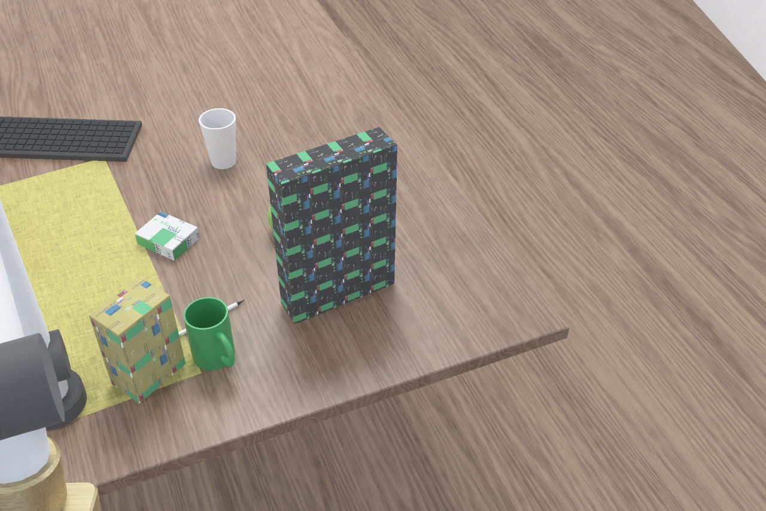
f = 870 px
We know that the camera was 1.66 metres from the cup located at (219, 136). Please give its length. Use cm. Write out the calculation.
Depth ≈ 166.0 cm (from the question)
Edges: (217, 108), (217, 168)
Span in pixels = 168 - 108 = 60 px
True span = depth × span in pixels / focal length = 166.0 × 60 / 870 = 11.4 cm
